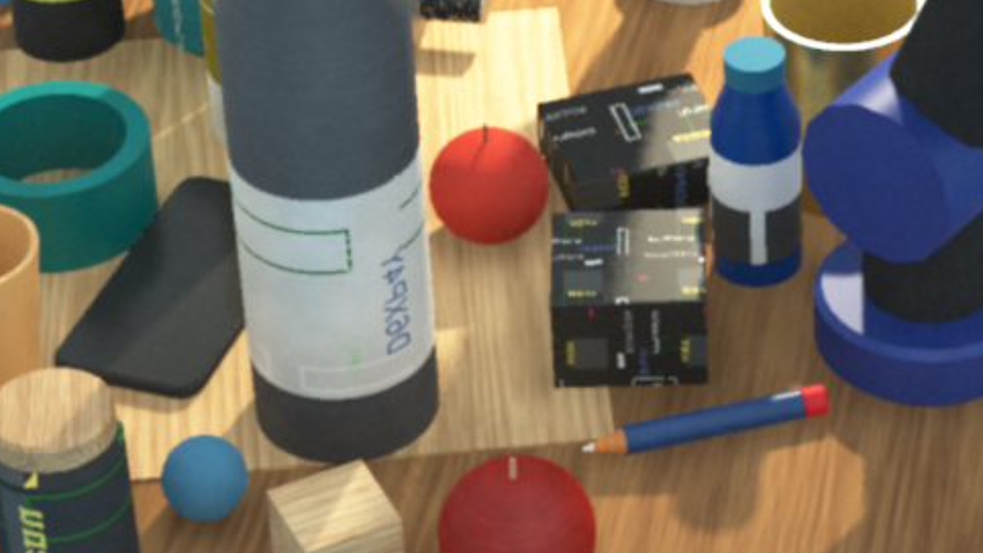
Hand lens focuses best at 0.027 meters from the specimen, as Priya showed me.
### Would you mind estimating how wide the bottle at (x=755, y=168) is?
0.04 meters

